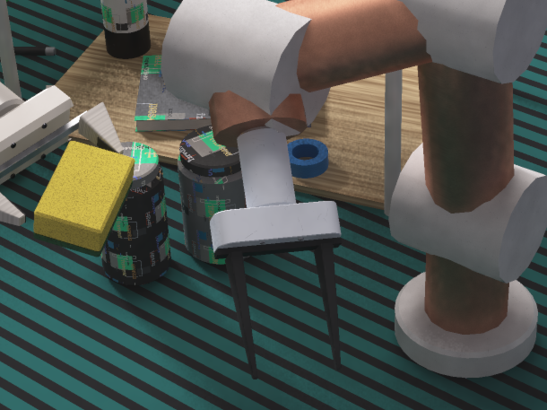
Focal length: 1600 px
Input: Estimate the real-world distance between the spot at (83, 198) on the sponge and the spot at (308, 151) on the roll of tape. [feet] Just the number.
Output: 2.3
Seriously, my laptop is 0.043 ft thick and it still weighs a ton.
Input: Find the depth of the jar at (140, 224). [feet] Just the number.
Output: 5.6
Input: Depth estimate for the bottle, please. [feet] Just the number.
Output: 6.8
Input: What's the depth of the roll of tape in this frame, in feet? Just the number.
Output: 6.3
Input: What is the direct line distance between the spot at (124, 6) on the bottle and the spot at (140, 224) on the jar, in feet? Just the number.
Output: 1.5
